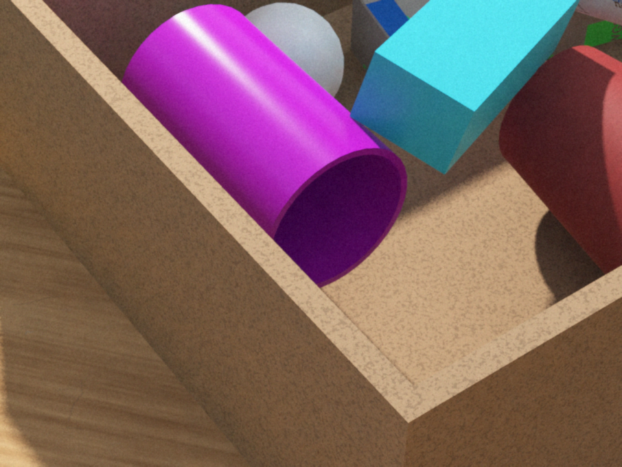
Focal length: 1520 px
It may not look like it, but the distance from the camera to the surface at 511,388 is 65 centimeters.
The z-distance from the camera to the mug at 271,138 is 77 centimeters.
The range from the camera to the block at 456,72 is 77 centimeters.
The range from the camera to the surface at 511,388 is 65 centimeters.
